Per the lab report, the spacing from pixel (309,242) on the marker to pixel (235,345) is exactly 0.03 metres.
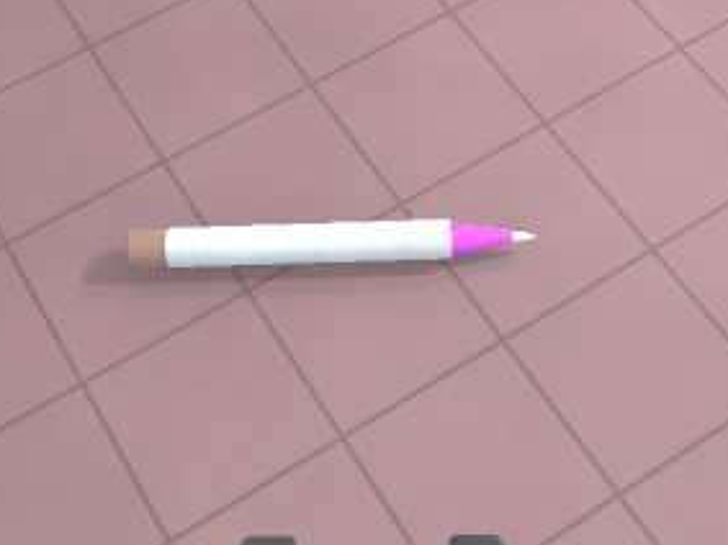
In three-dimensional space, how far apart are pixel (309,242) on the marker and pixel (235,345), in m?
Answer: 0.03 metres
